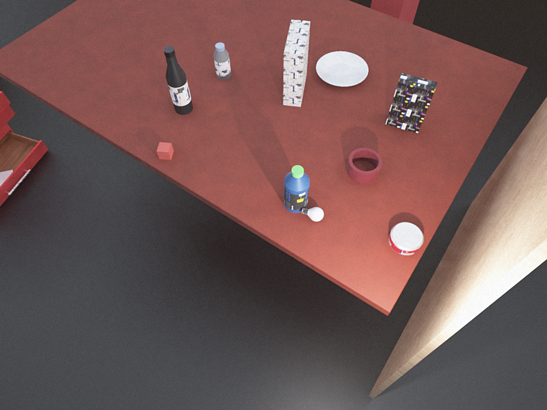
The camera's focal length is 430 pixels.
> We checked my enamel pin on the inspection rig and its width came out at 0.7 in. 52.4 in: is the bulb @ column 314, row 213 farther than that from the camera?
no
